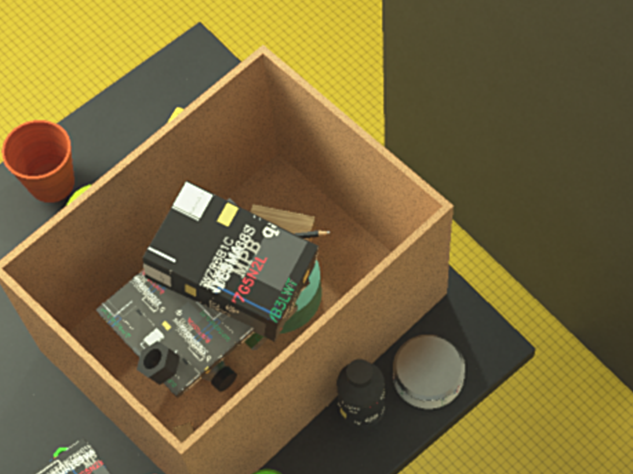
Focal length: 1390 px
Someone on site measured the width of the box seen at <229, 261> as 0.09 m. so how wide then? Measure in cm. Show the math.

Real size = 9.0 cm (given)
Answer: 9.0 cm
